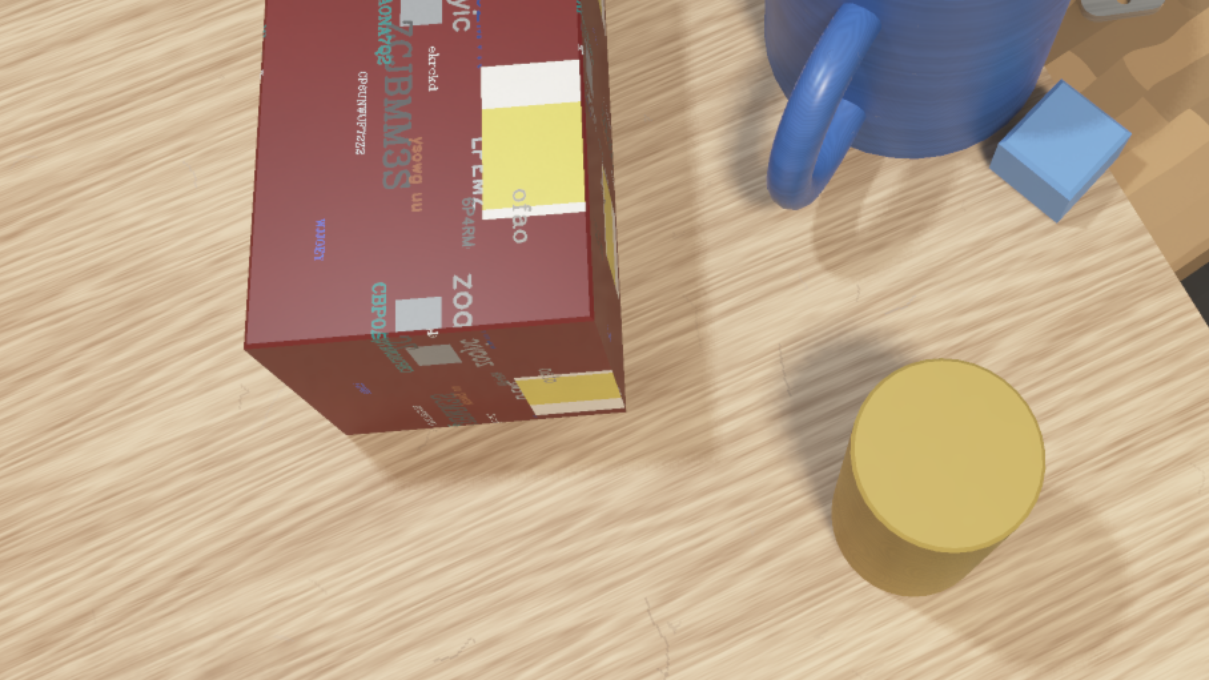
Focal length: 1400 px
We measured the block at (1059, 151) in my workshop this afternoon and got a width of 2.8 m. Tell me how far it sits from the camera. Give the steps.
2.8 m can't be right, so I'll go by the picture.
Actual size ≈ 2.8 cm
Opposite edges: (1020, 192), (1098, 106)
Size in the image = √((1098 − 1020)² + (192 − 106)²) = 116 px
Distance = focal length × actual size ÷ size in the image = 1400 × 2.8 ÷ 116 = 33.8 cm
